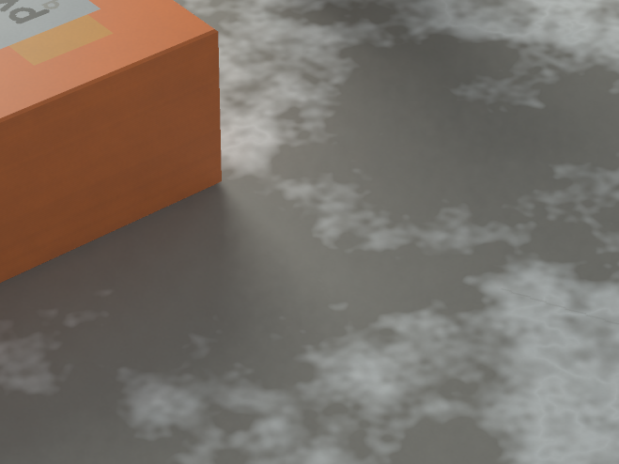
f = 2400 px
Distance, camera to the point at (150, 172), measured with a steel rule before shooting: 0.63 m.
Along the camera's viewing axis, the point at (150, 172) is 0.63 m out.
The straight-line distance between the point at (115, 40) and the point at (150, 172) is 0.04 m.
